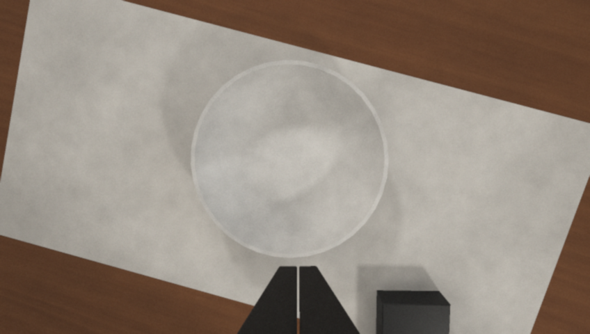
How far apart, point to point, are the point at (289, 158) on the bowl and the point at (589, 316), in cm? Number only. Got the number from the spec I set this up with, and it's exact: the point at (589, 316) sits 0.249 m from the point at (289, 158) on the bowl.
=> 24.9
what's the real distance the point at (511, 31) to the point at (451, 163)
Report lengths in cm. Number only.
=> 9.7
